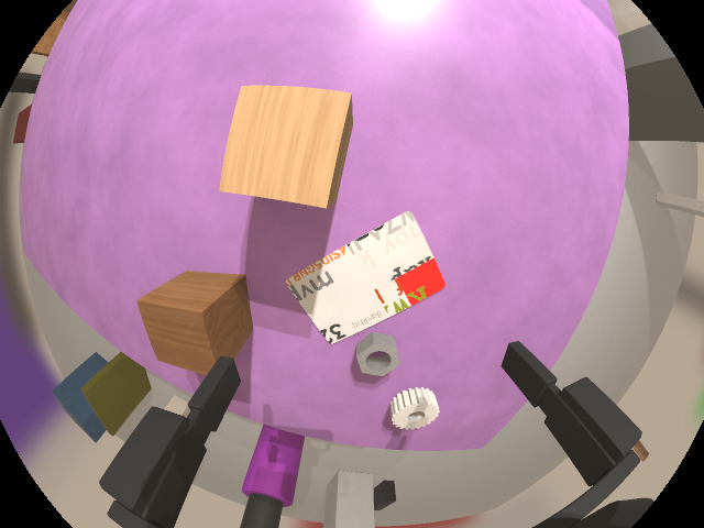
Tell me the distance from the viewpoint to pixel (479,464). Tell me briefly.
That's 146.4 cm.
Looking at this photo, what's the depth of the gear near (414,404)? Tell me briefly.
Maybe 15.4 cm.
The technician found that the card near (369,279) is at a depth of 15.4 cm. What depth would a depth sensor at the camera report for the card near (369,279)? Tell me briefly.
Based on your figure, 15.4 cm.
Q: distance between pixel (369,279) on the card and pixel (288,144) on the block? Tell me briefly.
I get 9.7 cm.
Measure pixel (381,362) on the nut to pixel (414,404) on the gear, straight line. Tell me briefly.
I get 5 cm.
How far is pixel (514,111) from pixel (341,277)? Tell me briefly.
Straight line: 17.2 cm.
